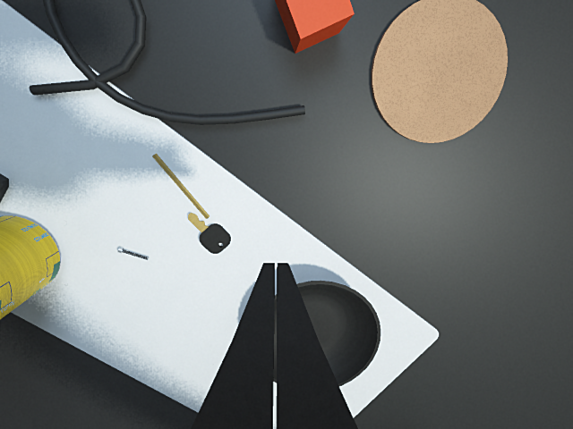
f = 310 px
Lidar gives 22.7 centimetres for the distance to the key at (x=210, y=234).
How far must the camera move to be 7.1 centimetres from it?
15.6 centimetres.
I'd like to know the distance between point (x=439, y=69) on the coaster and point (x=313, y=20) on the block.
Around 9.6 centimetres.
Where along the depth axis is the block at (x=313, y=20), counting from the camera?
Around 16.3 centimetres.
